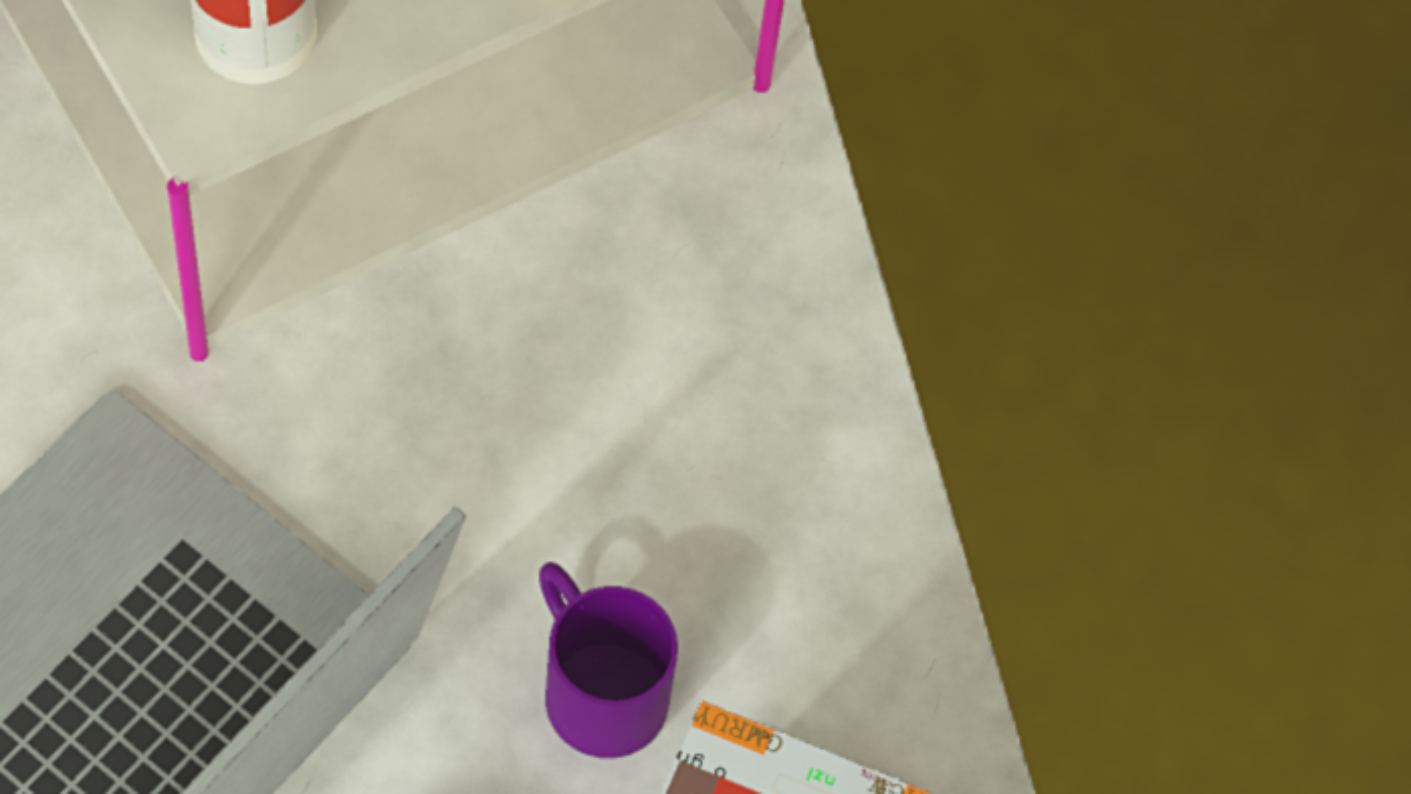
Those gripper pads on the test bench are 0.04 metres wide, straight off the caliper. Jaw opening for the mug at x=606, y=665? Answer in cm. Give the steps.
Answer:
Depth ≈ 200.3 cm
Edge pixels: (547, 662), (676, 655)
Size in pixels = √((676 − 547)² + (662 − 655)²) = 129 px
Focal length ≈ 3540 px
Physical size = depth × size in pixels ÷ focal length = 200.3 × 129 ÷ 3540 = 7.3 cm
